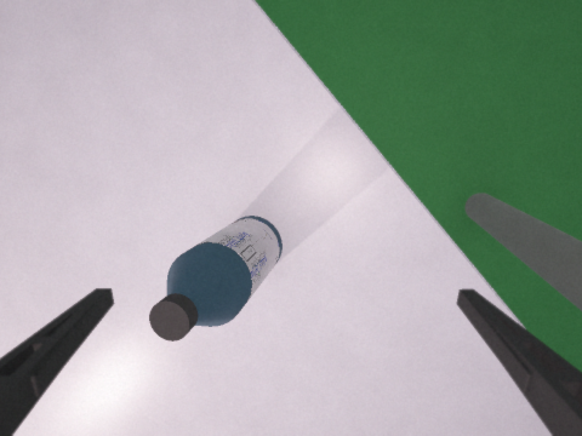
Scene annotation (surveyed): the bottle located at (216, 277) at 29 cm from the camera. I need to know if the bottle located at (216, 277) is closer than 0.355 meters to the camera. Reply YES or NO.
YES
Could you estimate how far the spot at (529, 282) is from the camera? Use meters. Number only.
1.174
